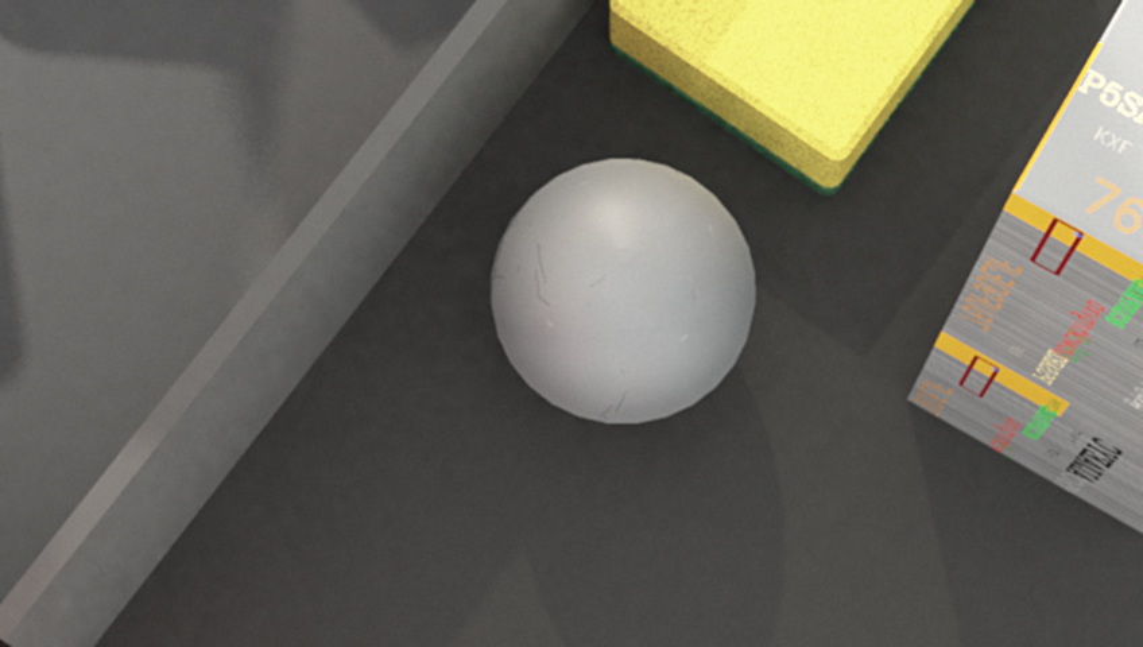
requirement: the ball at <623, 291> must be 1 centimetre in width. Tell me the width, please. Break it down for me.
Distance ≈ 66.2 cm
Edge pixels: (491, 291), (754, 291)
Span in pixels = 754 - 491 = 263 px
Focal length ≈ 2670 px
True span = distance * span in pixels / focal length = 66.2 * 263 / 2670 = 6.5 cm
